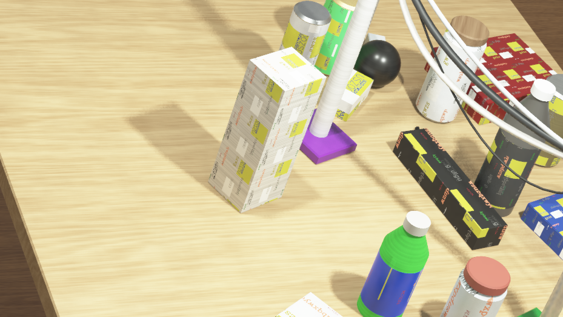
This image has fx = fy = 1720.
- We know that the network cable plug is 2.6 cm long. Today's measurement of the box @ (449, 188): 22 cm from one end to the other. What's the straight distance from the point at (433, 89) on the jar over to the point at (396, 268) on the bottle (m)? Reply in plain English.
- It comes to 0.48 metres.
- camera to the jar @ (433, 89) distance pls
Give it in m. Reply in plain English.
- That's 2.56 metres.
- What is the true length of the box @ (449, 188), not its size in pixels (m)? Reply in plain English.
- 0.22 metres.
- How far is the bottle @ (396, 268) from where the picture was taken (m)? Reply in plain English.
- The camera is 2.13 metres from the bottle @ (396, 268).
